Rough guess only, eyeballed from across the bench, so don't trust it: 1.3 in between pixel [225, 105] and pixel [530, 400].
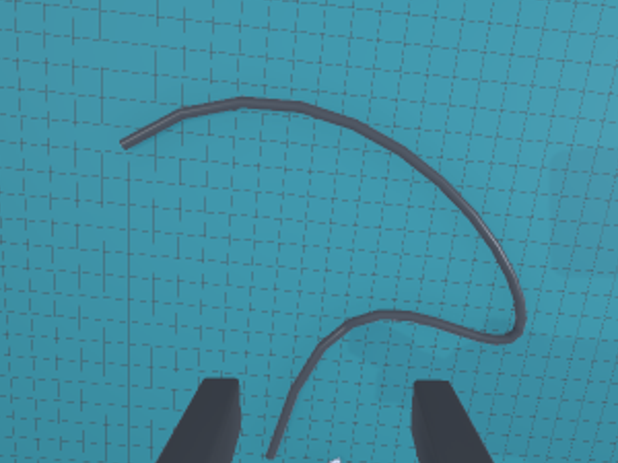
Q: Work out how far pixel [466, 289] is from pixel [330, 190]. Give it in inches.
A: 2.6
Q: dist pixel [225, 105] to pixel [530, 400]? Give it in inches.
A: 6.7
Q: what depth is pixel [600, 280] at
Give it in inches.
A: 6.9
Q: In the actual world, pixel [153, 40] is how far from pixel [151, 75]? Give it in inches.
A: 0.5
